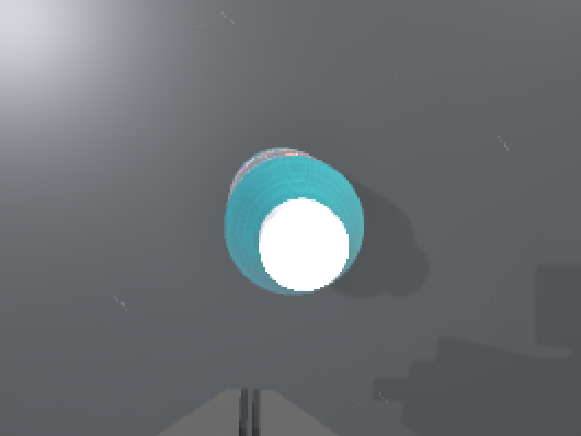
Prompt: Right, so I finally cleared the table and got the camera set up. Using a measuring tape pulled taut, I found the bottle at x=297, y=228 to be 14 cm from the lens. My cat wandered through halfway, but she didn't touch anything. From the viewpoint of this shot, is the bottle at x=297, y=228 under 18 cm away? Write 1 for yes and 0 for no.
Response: 1

